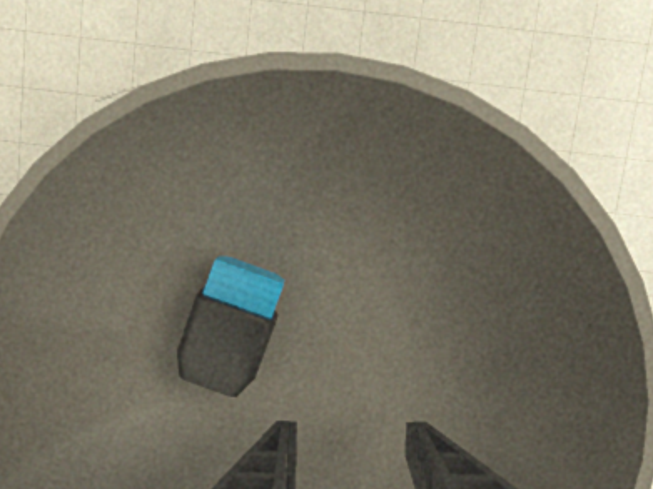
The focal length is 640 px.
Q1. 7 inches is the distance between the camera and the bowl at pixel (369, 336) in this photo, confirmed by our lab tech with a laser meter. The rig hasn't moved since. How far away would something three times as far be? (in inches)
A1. 21

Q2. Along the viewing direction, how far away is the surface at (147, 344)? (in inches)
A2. 7

